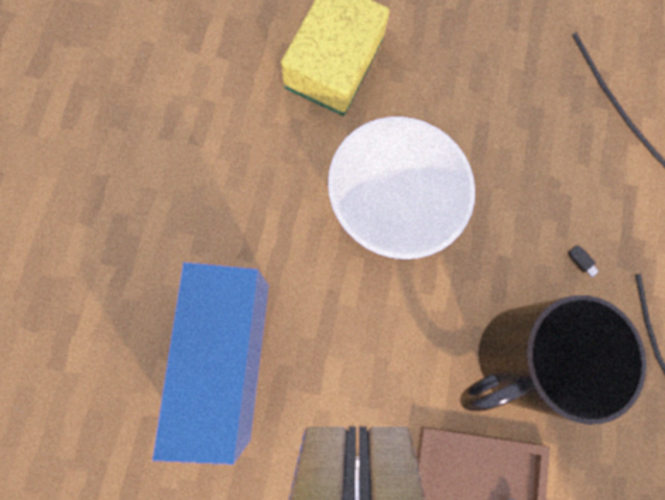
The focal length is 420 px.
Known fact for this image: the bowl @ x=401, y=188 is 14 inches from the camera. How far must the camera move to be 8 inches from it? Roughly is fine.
6 inches
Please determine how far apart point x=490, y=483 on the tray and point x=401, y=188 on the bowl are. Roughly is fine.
approx. 10 inches
